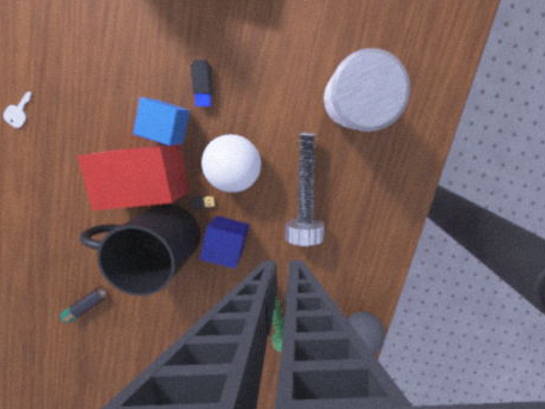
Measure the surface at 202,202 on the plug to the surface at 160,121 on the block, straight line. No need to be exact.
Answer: 11 centimeters
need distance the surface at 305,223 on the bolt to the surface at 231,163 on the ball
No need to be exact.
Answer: 11 centimeters
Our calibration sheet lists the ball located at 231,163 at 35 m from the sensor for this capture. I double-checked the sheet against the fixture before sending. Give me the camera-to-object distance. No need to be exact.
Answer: Roughly 35 centimeters. The 35 m figure must have the wrong number or unit.
